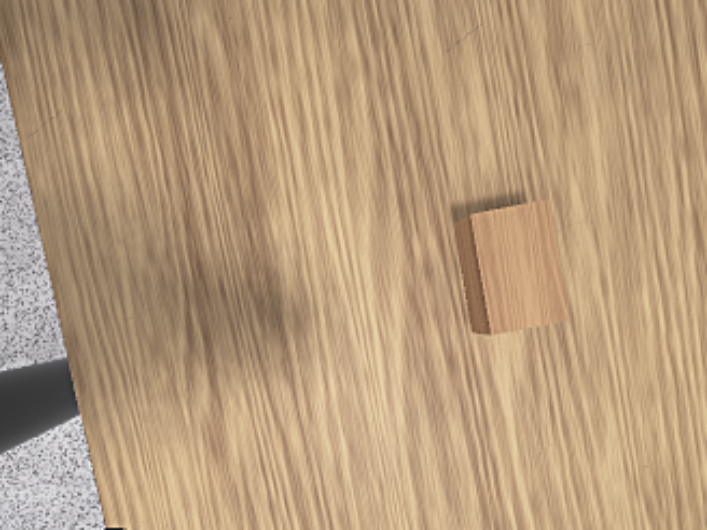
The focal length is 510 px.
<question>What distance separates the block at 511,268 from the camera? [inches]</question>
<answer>10.3 inches.</answer>
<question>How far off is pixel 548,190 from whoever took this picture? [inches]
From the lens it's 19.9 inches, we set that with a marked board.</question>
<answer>19.9 inches.</answer>
